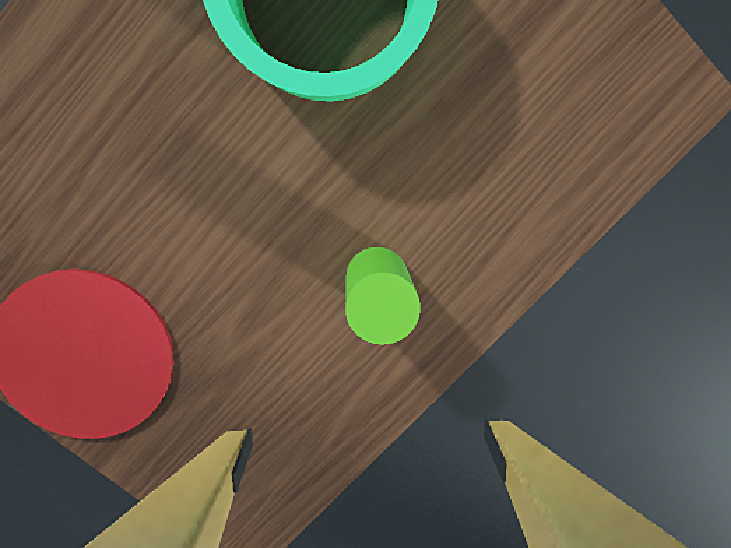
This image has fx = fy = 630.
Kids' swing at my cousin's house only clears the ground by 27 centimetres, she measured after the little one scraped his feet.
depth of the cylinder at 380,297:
26.5 centimetres
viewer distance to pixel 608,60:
30.1 centimetres
